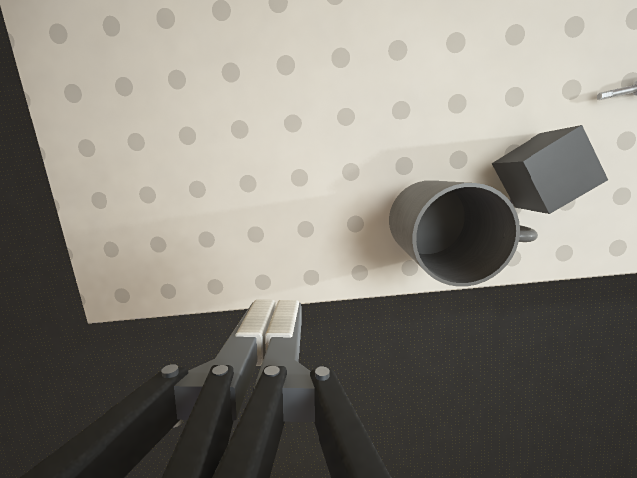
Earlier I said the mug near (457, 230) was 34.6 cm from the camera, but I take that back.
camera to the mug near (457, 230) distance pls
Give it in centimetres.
34.9
